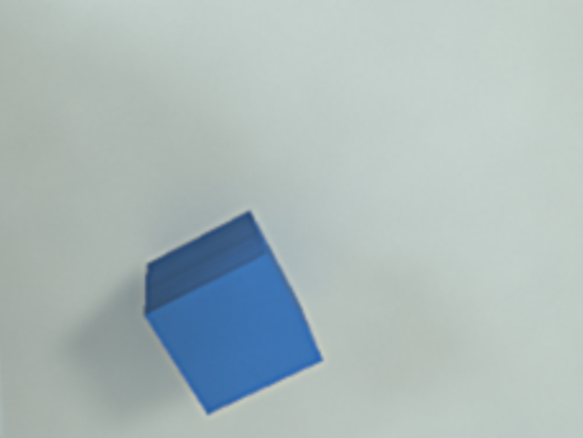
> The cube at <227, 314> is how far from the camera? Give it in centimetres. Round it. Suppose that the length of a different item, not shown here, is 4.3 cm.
Roughly 15 cm
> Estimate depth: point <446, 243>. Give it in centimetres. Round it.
Roughly 19 cm
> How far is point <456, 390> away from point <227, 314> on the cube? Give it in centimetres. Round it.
Roughly 8 cm
